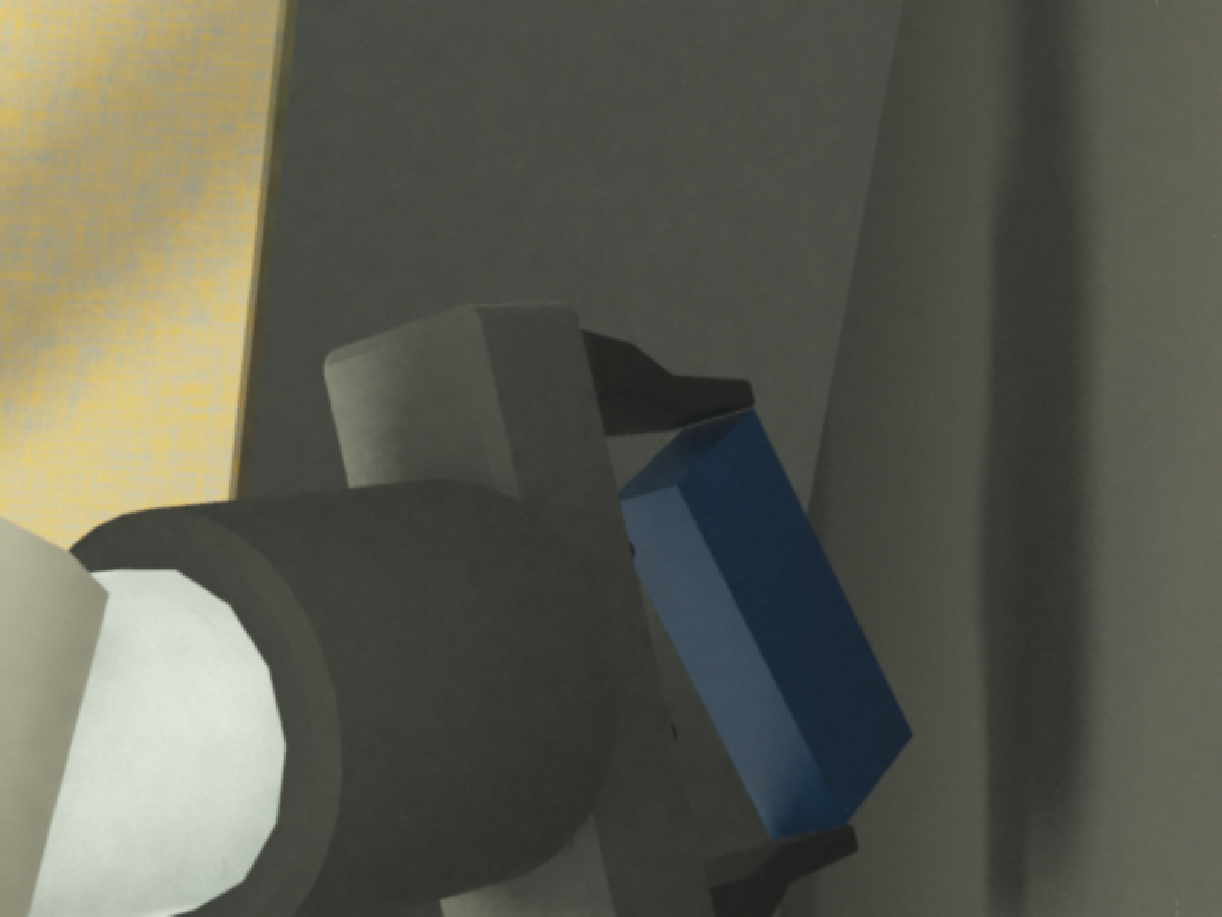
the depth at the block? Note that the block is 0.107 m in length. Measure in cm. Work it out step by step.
Physical span ≈ 10.7 cm (from the question)
Edge pixels: (671, 440), (853, 812)
Apparent span = √((853 - 671)² + (812 - 440)²) = 414 px
Focal length ≈ 3080 px
Distance from the camera = focal length · physical span / apparent span = 3080 · 10.7 / 414 = 79.6 cm
